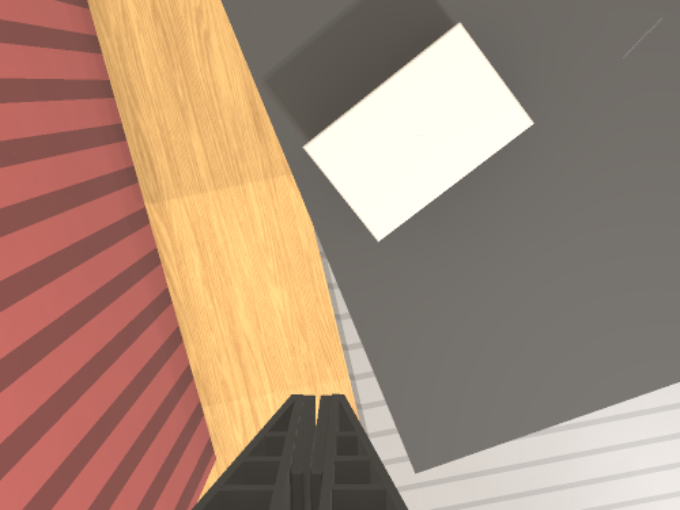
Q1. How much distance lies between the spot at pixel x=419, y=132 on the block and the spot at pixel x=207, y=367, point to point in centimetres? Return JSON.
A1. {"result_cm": 85.3}

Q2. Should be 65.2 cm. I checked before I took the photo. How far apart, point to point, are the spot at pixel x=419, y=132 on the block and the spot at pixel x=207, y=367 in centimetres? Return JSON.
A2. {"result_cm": 65.2}

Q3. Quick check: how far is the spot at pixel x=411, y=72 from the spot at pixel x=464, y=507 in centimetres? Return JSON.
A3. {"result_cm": 10.9}

